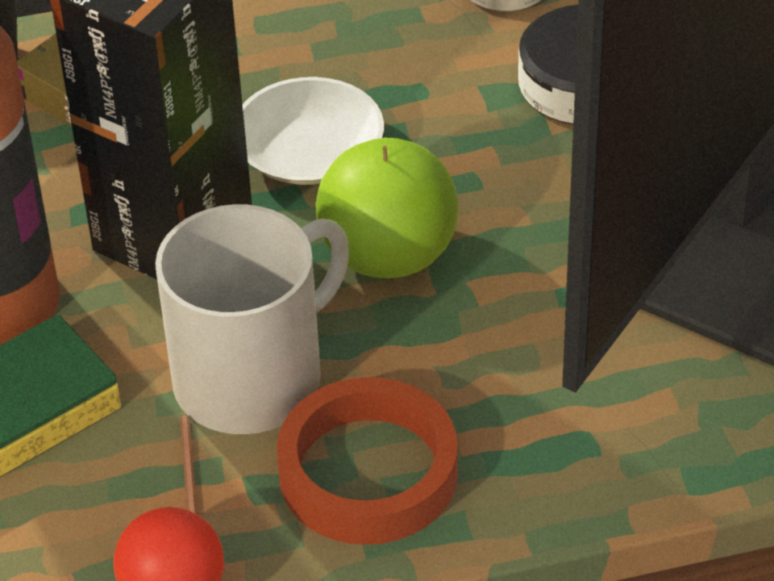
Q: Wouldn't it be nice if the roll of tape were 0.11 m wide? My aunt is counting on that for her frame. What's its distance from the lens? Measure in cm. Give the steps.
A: True size ≈ 9.7 cm
Endpoints: (277, 461), (457, 461)
Size in the image = 457 − 277 = 180 px
Focal length ≈ 2320 px
Depth = focal length × true size / size in the image = 2320 × 9.7 / 180 = 125.0 cm
